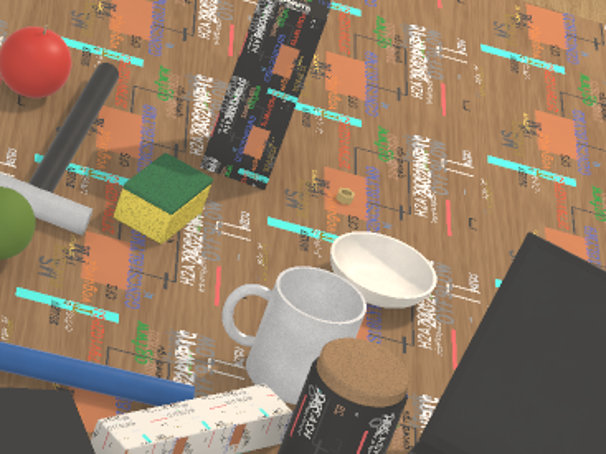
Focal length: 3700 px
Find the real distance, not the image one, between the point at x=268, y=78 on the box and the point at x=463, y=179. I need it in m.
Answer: Straight line: 0.3 m.
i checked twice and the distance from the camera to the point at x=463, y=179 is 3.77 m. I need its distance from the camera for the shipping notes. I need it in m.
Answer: That's given as 3.77 m.
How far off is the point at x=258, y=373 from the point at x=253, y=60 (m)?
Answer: Straight line: 0.37 m.
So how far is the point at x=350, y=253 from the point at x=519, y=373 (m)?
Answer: It comes to 0.3 m.
